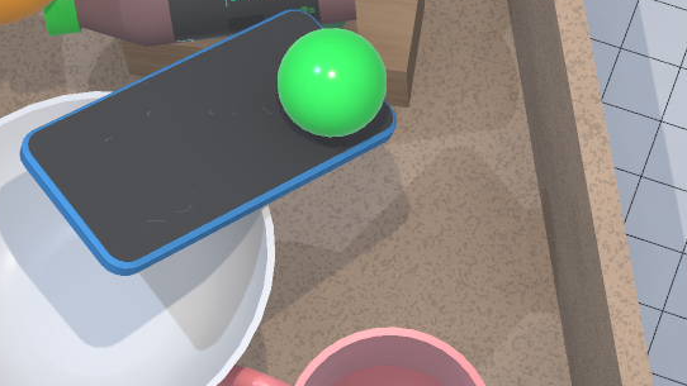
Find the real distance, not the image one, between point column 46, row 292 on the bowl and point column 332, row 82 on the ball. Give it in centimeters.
~15.2 cm

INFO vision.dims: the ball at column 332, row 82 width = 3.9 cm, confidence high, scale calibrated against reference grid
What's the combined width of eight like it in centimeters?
31.2 cm

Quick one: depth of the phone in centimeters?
~97.2 cm

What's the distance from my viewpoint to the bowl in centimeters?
~100.8 cm

